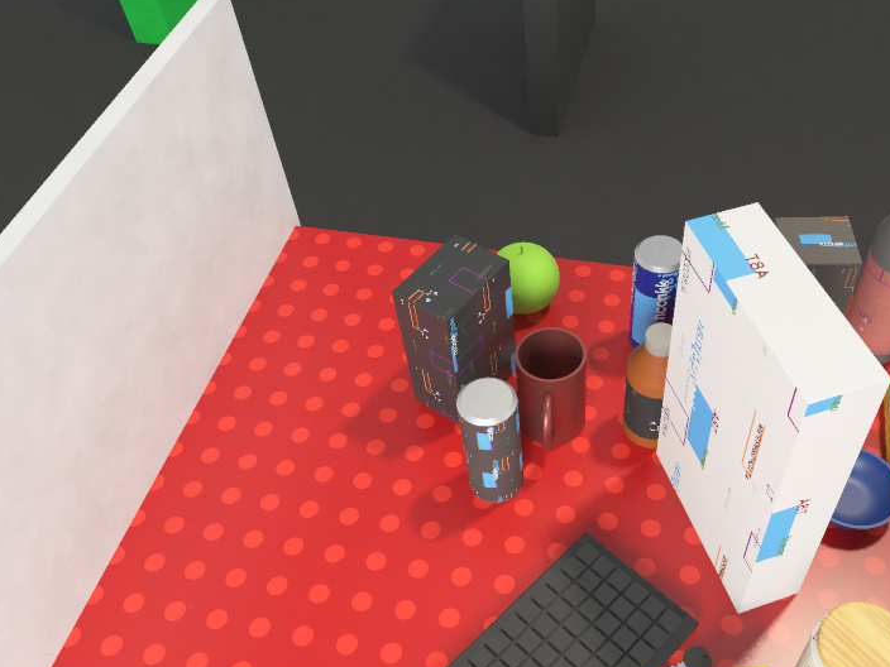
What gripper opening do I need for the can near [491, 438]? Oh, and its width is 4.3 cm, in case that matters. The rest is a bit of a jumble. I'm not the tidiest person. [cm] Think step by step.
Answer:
Physical size = 4.3 cm, as given
Answer: 4.3 cm
